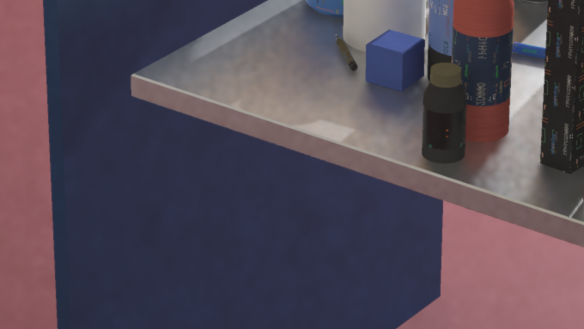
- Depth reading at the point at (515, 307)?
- 12.1 feet.
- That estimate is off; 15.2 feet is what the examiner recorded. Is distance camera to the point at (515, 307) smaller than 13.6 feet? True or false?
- False.
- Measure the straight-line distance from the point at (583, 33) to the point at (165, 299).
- 3.2 feet.
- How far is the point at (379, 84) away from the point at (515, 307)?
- 3.9 feet.
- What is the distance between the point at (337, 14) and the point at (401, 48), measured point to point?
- 0.8 feet.
